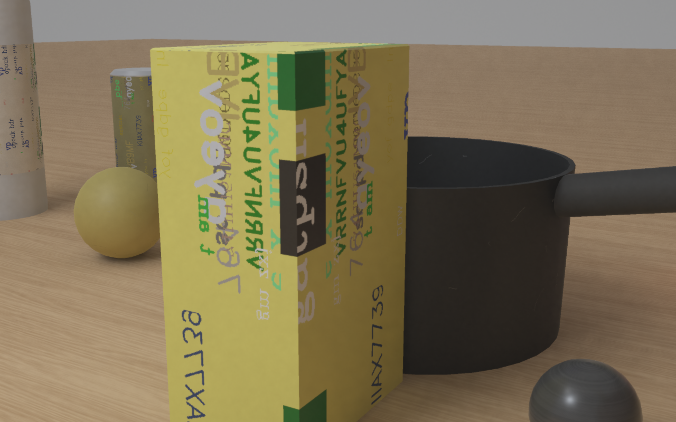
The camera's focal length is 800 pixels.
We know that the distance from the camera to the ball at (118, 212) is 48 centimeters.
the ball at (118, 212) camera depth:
48 centimeters
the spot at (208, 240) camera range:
27 centimeters
